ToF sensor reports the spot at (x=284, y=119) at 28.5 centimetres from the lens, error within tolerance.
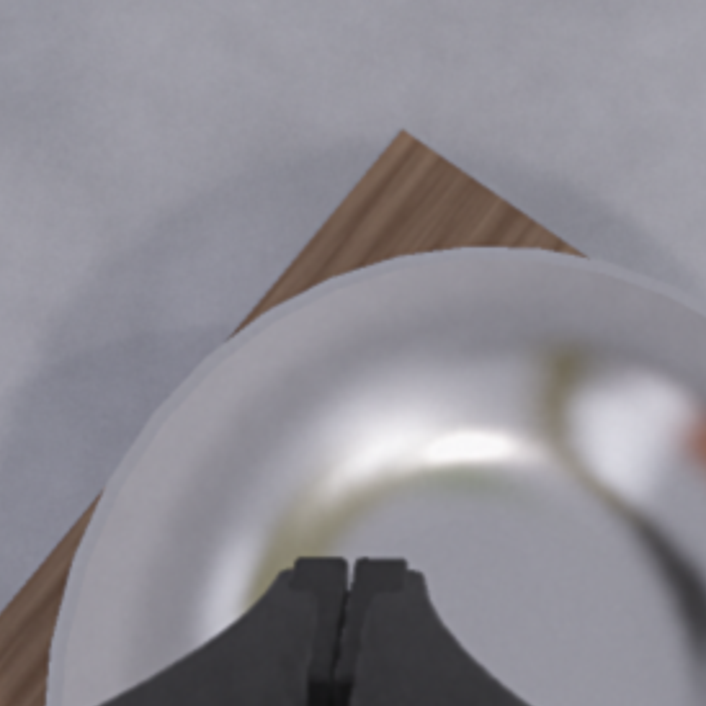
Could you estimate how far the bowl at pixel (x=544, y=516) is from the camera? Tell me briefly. That's 25.7 centimetres.
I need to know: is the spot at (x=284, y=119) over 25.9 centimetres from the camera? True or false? True
